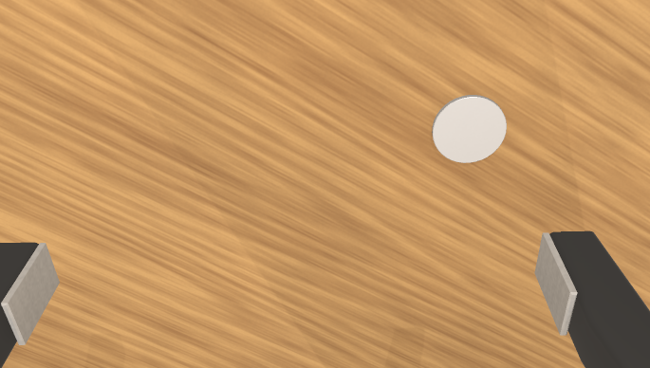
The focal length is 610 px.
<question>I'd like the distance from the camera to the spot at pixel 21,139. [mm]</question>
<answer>203 millimetres</answer>
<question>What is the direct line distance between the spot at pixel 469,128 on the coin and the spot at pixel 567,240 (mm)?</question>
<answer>85 millimetres</answer>
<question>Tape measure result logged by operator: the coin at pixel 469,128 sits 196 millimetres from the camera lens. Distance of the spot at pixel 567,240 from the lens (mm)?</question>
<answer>116 millimetres</answer>
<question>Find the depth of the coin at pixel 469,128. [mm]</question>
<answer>196 millimetres</answer>
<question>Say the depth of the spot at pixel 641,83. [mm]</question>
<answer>189 millimetres</answer>
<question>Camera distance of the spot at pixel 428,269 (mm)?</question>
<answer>229 millimetres</answer>
